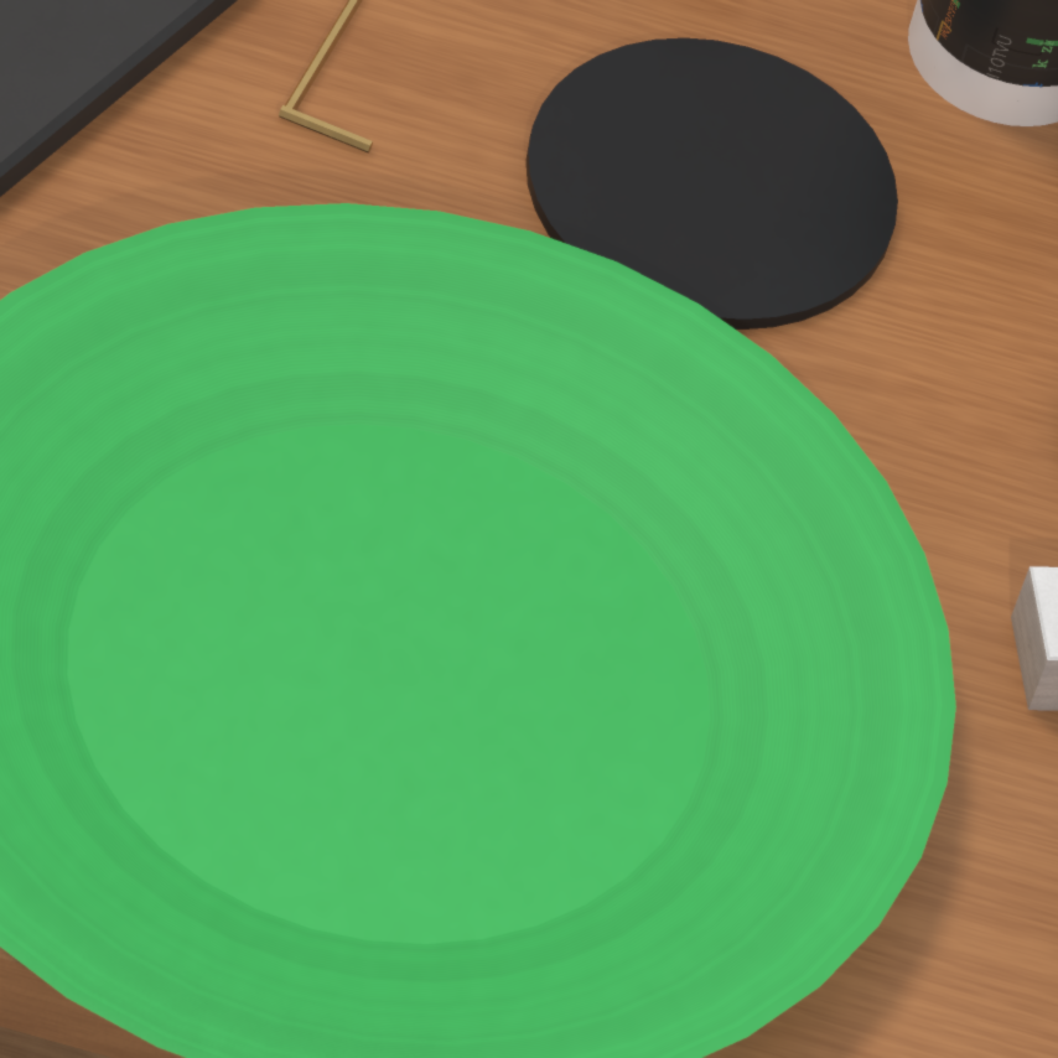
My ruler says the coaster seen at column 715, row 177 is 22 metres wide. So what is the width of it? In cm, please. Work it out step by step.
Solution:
22 metres can't be right, so I'll go by the picture.
Depth: about 138.6 cm
Edge pixels: (552, 92), (883, 255)
Apparent size = sqrt((883 - 552)^2 + (255 - 92)^2) = 369 px
Focal length: about 5540 px
Physical size = depth * apparent size / focal length = 138.6 * 369 / 5540 = 9.2 cm
